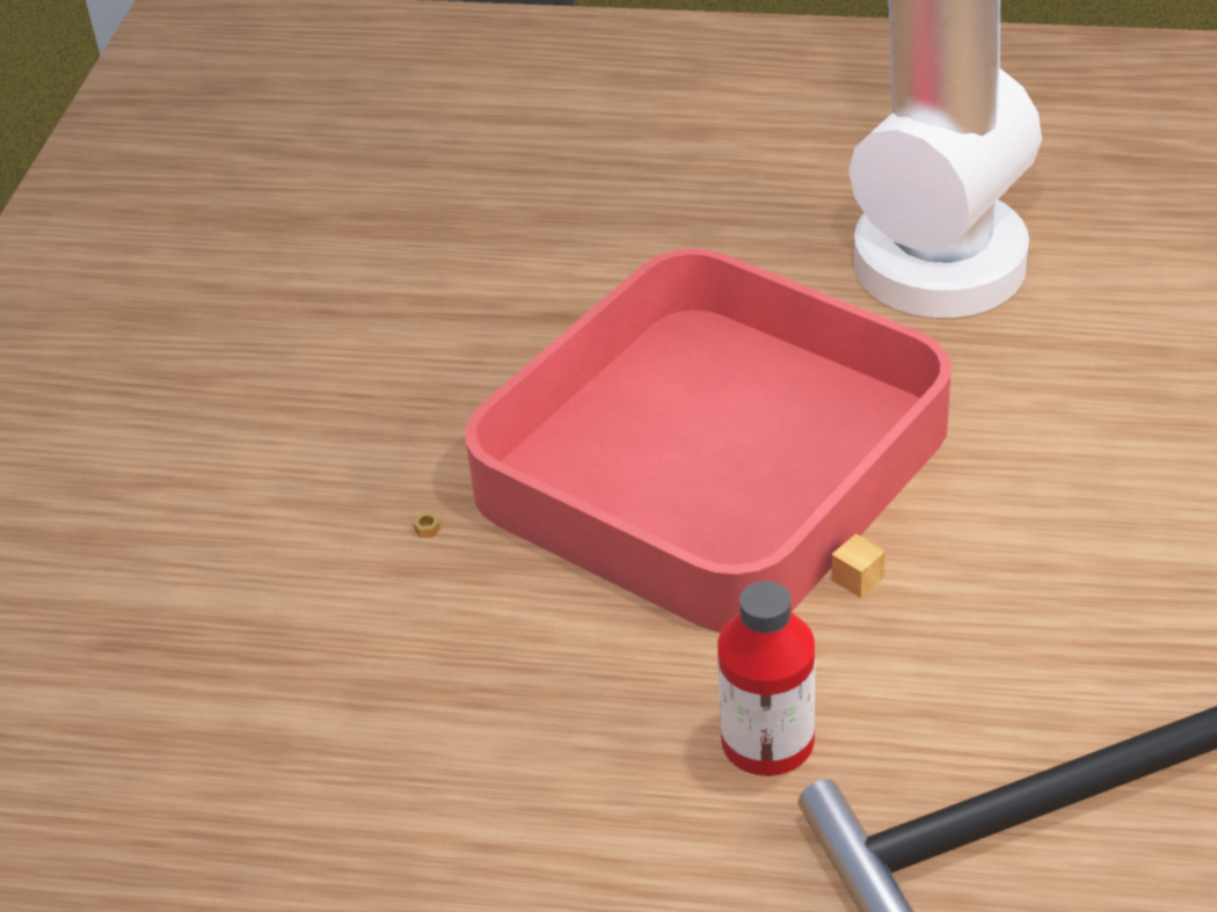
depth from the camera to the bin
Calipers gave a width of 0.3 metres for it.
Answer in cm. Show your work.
Real size ~ 30.0 cm (from the question)
Edge pixels: (546, 348), (880, 514)
Apparent size = sqrt((880 - 546)**2 + (514 - 348)**2) = 373 px
Focal length ~ 2090 px
Depth = focal length * real size / apparent size = 2090 * 30.0 / 373 = 168.1 cm
